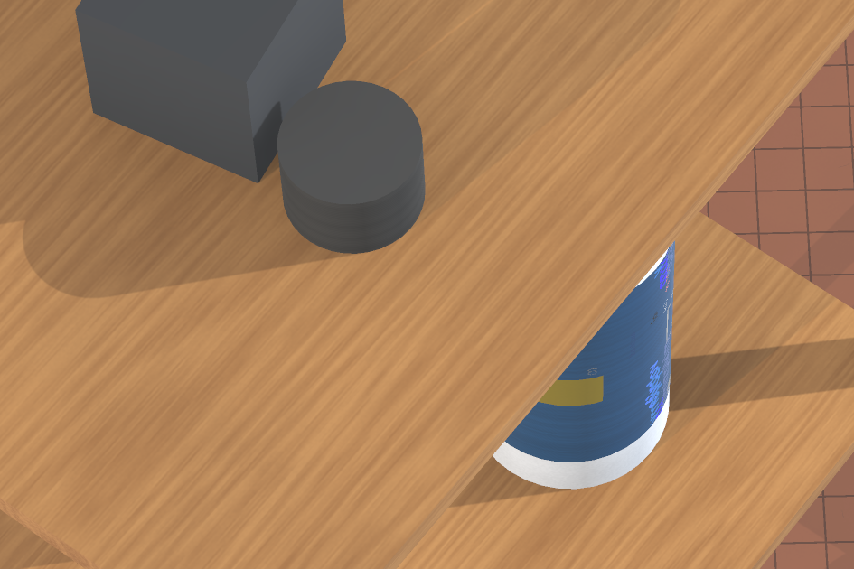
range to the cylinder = 936 mm
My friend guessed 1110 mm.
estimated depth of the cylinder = 936 mm
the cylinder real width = 29 mm
